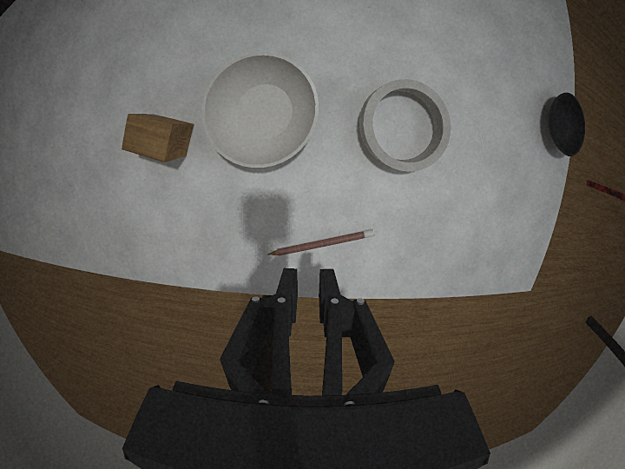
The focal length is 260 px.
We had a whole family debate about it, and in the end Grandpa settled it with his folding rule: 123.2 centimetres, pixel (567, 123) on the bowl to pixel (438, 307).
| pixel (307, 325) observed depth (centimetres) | 131.2 |
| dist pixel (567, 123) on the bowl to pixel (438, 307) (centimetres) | 123.2 |
